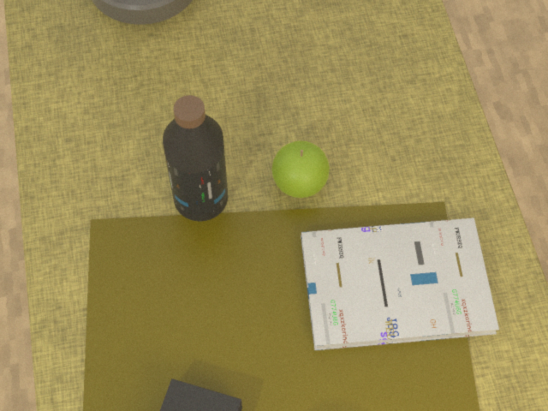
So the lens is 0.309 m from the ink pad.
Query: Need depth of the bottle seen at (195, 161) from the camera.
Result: Roughly 0.908 m
